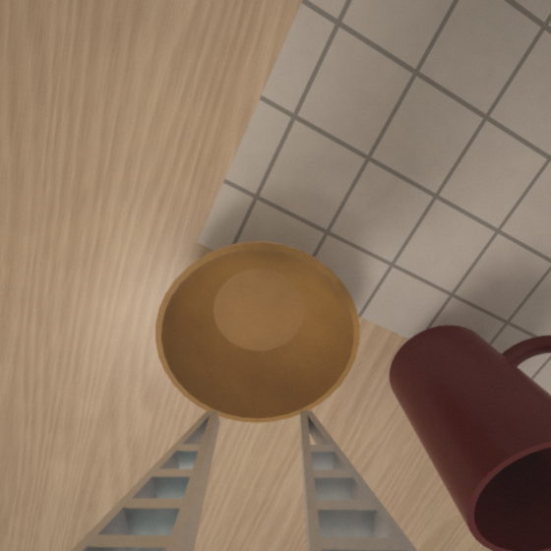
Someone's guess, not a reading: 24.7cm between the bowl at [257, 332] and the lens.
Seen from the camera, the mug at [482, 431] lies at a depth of 14.5cm.
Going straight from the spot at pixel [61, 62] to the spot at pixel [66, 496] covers 28.8cm.
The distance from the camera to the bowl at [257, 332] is 20.6cm.
